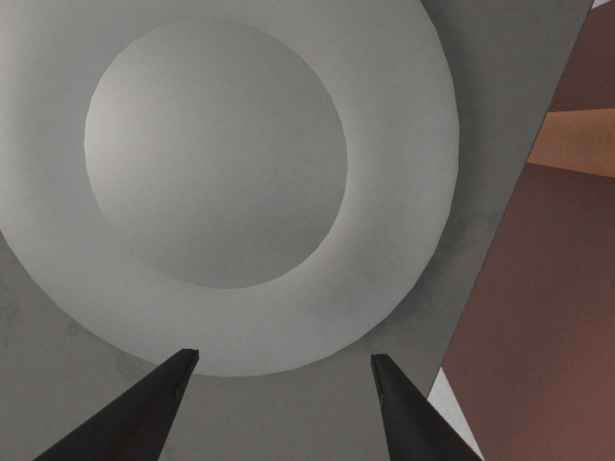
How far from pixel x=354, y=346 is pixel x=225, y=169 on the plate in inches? 5 in
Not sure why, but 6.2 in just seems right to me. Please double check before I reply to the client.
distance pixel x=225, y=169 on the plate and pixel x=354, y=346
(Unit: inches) 5 in
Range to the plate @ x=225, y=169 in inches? 7.2 in
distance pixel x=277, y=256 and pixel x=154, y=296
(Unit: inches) 2.9 in
